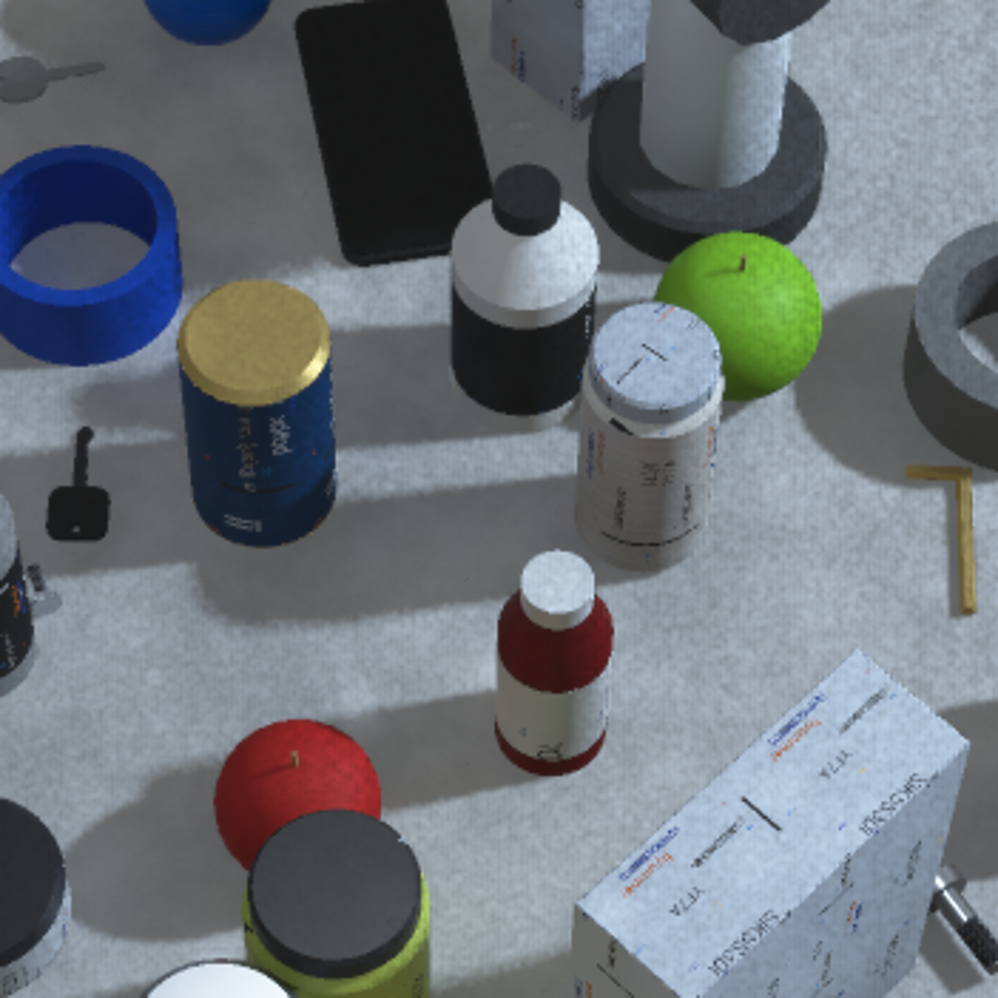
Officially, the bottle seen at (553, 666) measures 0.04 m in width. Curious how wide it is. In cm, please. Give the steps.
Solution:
Actual size = 4.0 cm (given)
No estimate is needed, so the answer is 4.0 cm.
